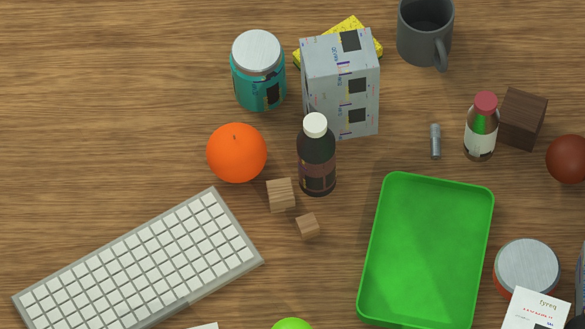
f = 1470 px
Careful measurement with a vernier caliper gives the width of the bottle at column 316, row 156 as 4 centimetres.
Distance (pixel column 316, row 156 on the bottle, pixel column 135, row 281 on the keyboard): 23 centimetres
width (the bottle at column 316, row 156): 4 centimetres
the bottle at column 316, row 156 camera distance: 153 centimetres
